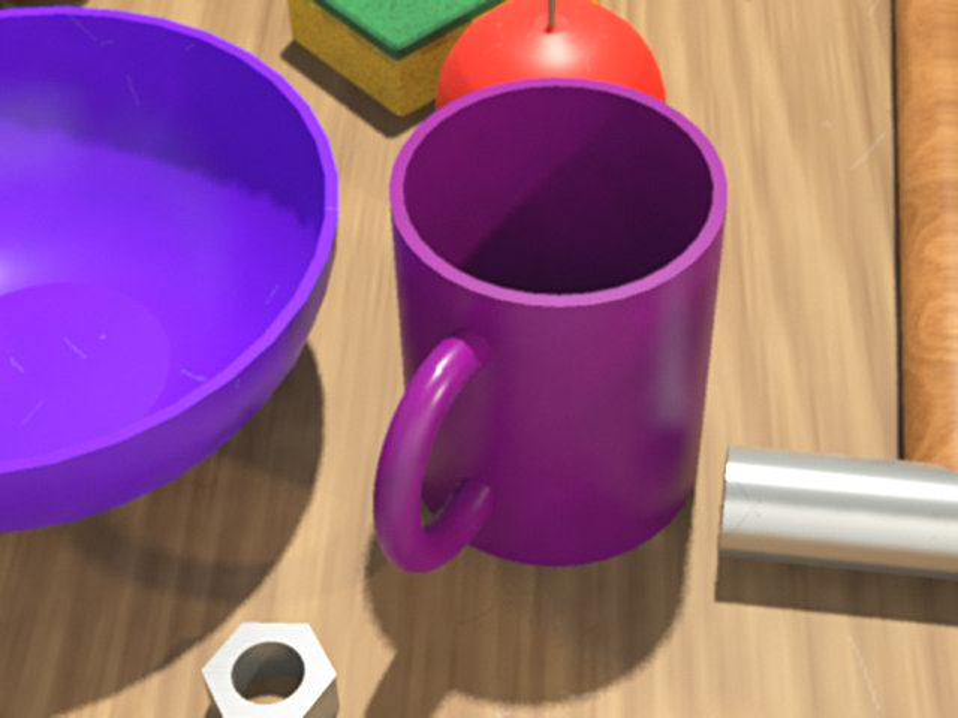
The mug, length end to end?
It's about 114 mm long.
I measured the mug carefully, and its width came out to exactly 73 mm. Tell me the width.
73 mm
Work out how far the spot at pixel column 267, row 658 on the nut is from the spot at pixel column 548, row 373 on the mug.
It comes to 99 mm.
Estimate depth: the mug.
It's 398 mm away.
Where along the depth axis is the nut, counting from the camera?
427 mm from the camera.
